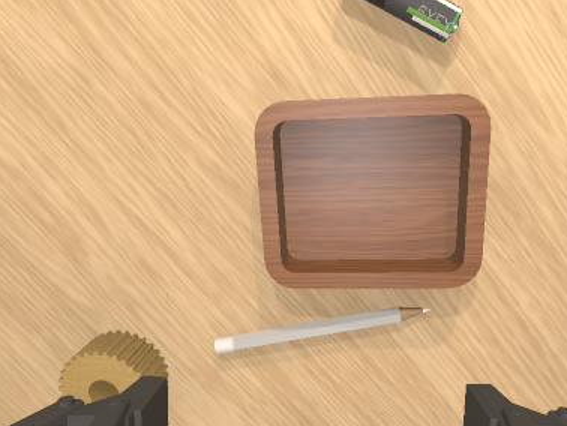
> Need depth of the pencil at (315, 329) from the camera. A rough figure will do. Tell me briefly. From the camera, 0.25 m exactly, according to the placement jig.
It's 0.25 m, as stated.
